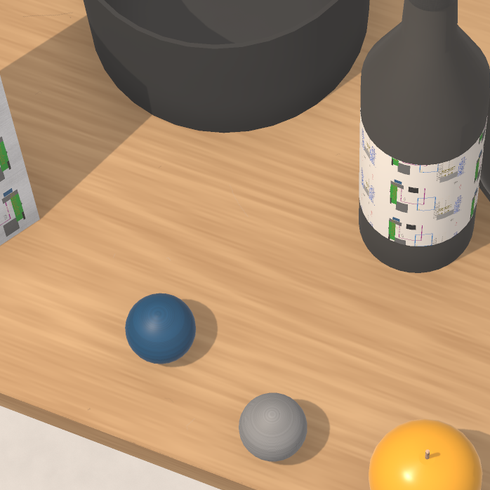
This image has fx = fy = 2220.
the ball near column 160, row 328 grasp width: 0.04 m
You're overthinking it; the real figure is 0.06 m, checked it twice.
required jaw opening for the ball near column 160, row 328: 0.06 m
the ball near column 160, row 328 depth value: 1.88 m
